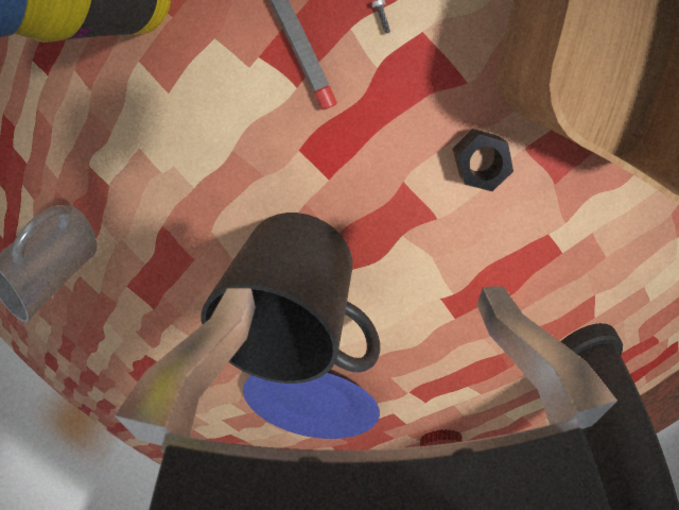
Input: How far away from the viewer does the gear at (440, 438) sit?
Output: 36.1 cm or so.
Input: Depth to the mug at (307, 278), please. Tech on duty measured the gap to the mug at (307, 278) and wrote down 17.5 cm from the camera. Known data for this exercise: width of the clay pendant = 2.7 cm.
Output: Depth: 17.5 cm.
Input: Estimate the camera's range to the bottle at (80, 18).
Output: It's 9.4 cm away.
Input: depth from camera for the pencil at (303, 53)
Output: The camera is 16 cm from the pencil at (303, 53).
